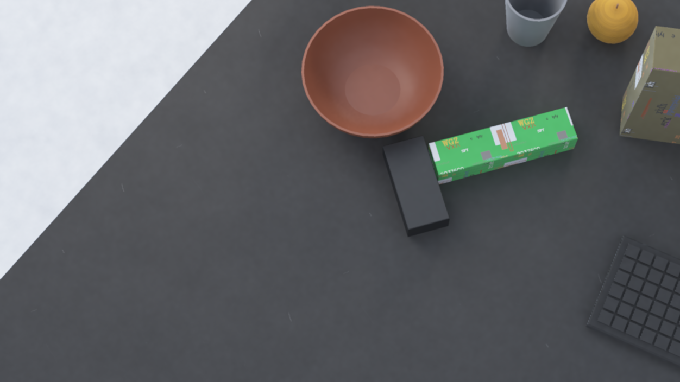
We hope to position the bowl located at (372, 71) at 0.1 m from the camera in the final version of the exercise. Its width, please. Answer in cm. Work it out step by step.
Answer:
Depth ≈ 172.9 cm
Edge pixels: (324, 119), (420, 23)
Size in the image = √((420 − 324)² + (119 − 23)²) = 136 px
Focal length ≈ 1310 px
Real size = depth × size in the image ÷ focal length = 172.9 × 136 ÷ 1310 = 17.9 cm
